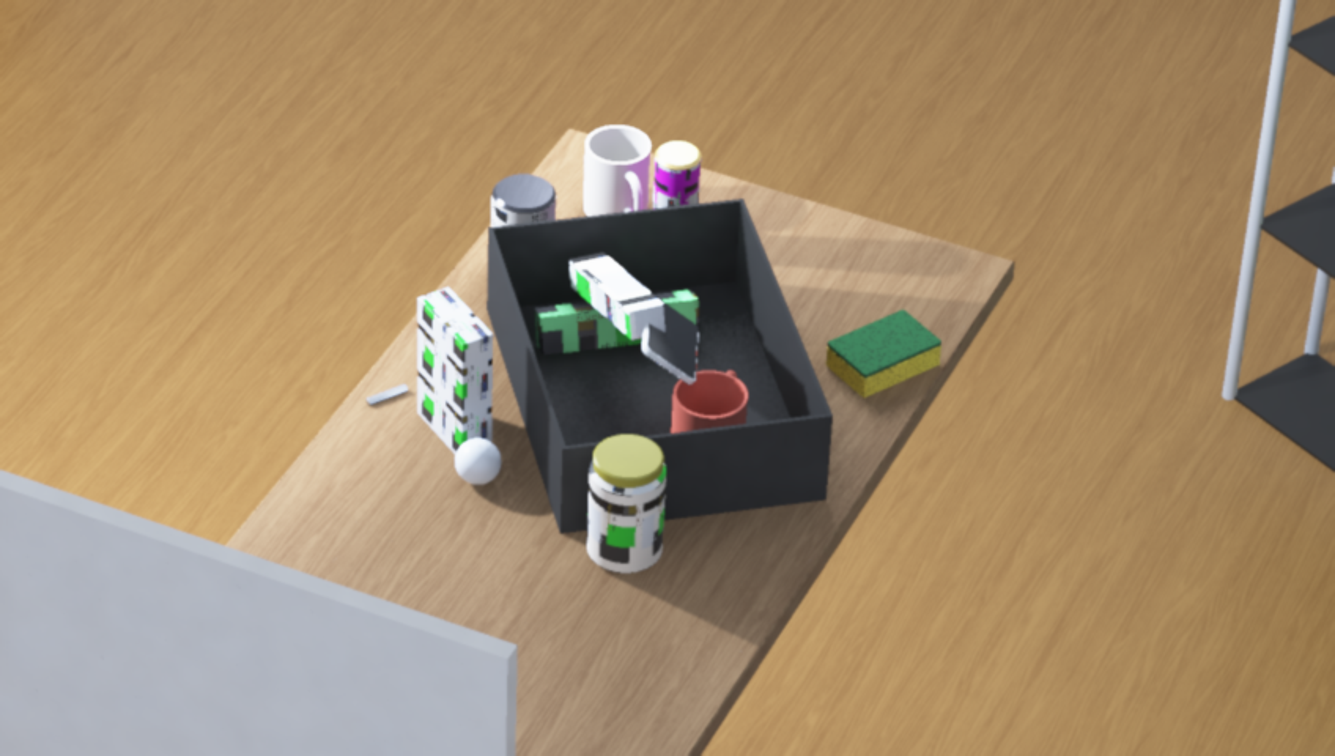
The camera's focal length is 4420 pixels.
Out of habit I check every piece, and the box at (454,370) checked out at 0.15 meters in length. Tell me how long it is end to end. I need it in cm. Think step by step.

Real span: about 15.0 cm (as stated)
Answer: 15.0 cm
